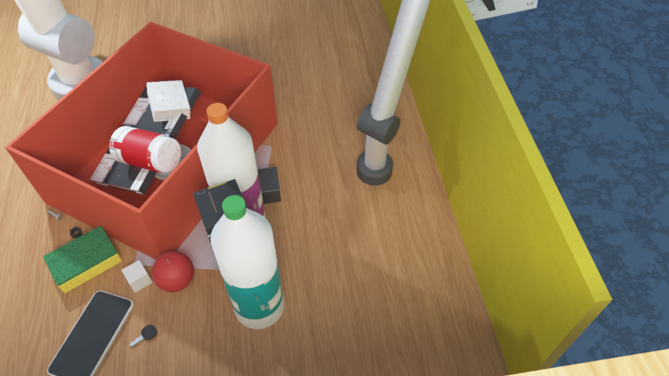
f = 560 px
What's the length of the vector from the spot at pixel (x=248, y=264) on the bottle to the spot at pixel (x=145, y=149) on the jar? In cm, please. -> Around 35.7 centimeters, point to point.
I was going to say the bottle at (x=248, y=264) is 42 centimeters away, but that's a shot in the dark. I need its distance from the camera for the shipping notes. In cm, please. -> About 78 centimeters from the camera.
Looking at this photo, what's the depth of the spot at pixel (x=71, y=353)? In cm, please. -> 92.6 centimeters, roughly.
